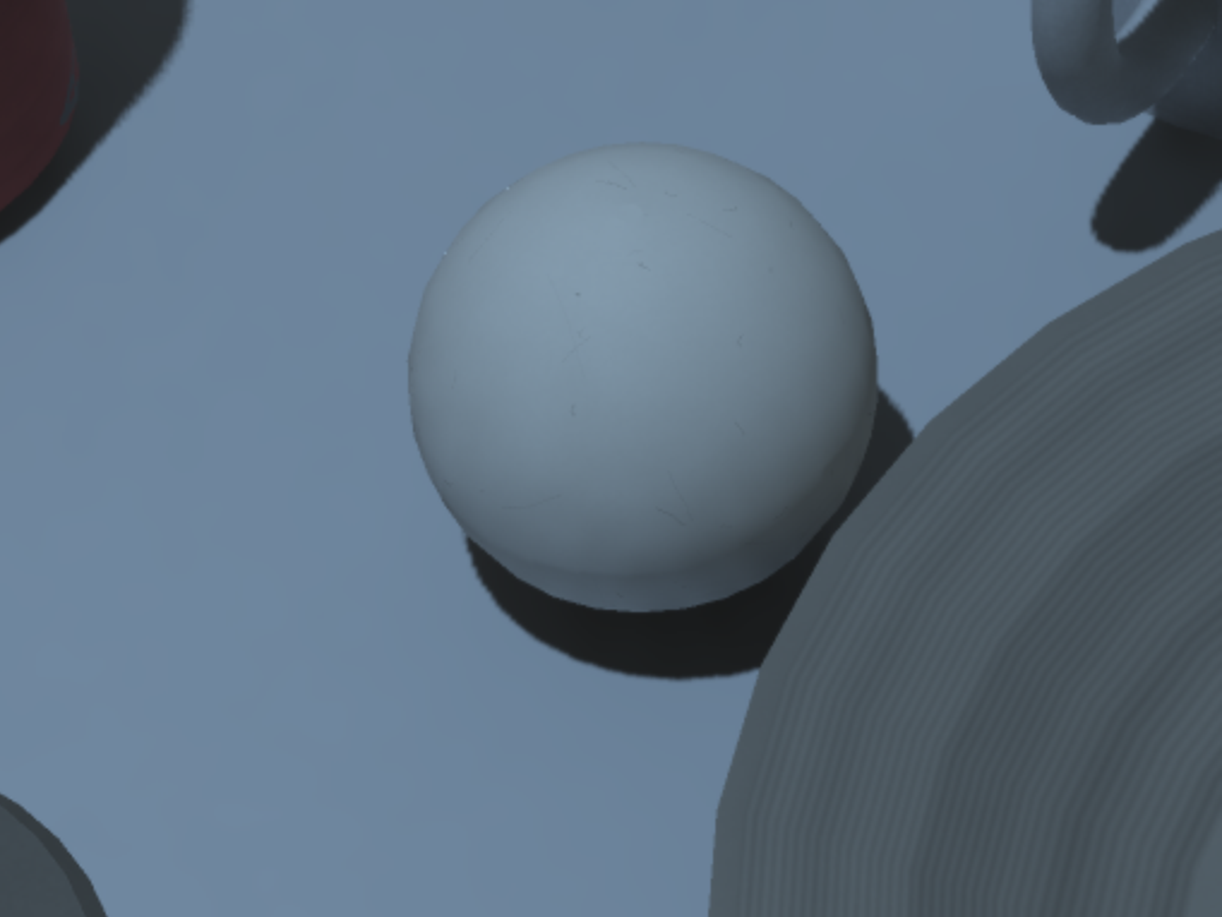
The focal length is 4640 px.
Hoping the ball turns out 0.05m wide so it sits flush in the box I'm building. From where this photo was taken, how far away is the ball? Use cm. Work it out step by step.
True size ~ 5.5 cm
Edges: (409, 376), (877, 376)
Size in pixels = 877 - 409 = 468 px
Depth = focal length * true size / size in pixels = 4640 * 5.5 / 468 = 54.5 cm
